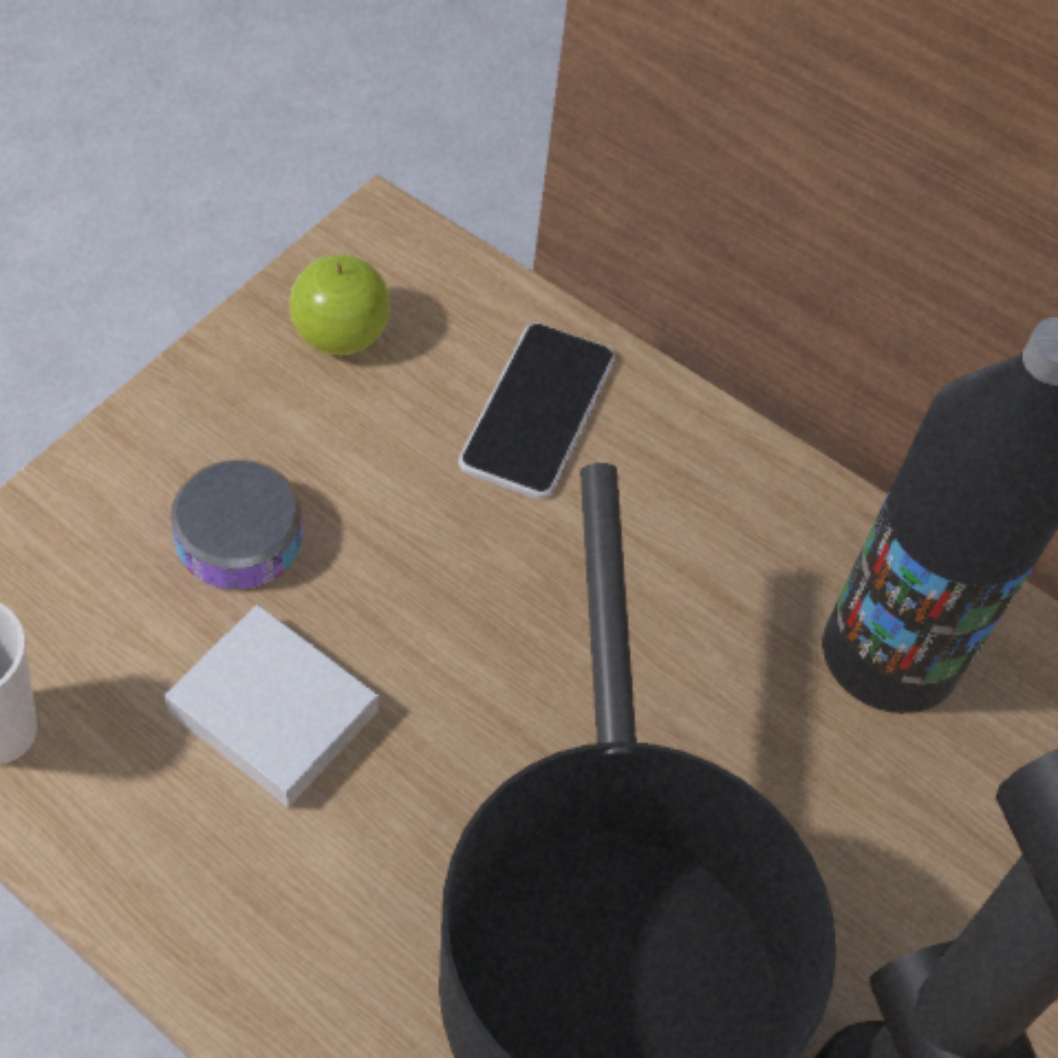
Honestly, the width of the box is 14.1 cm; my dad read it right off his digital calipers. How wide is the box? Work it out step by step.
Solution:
Actual span ~ 14.1 cm (your figure)
There's nothing to calculate: the width is 14.1 cm.
